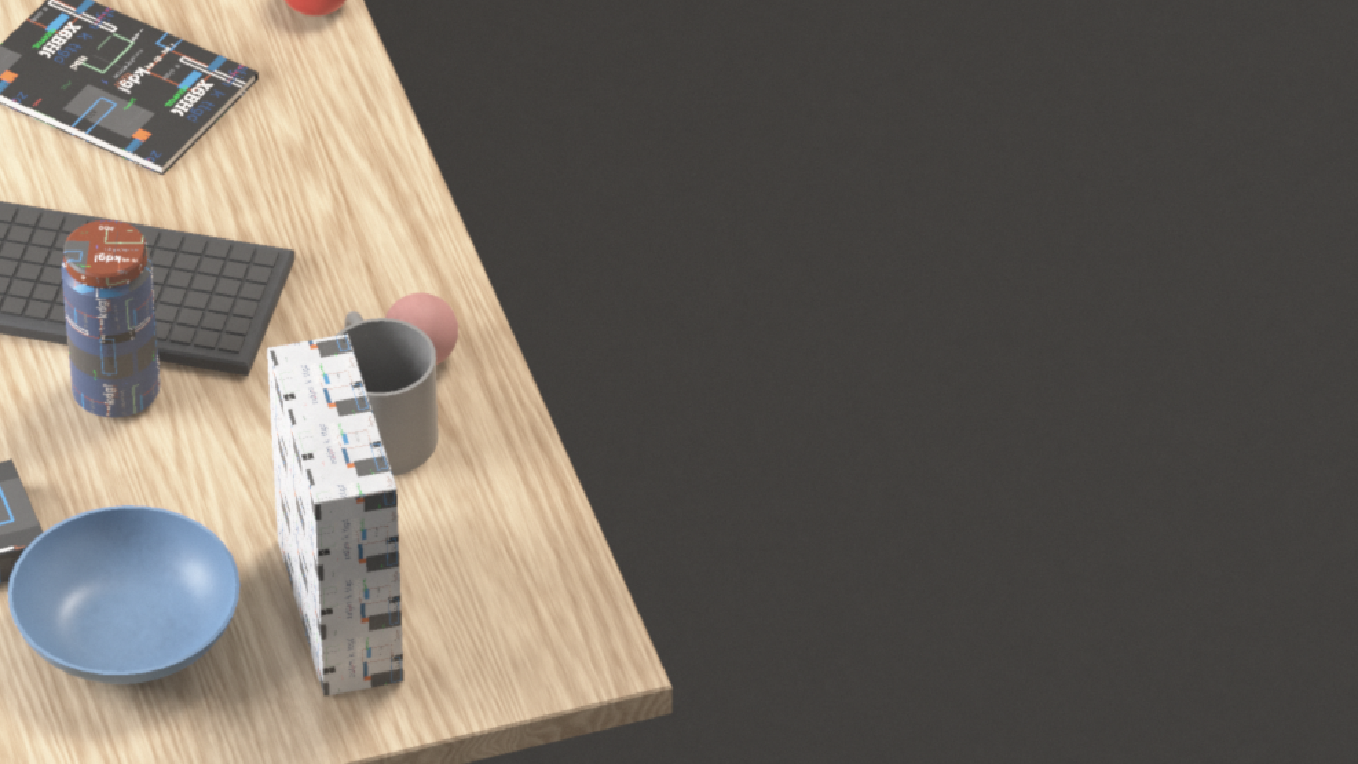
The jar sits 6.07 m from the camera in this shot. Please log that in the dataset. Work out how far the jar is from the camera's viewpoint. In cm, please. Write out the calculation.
Distance ≈ 607.0 cm, as given
There's nothing to calculate: the depth is 607.0 cm.
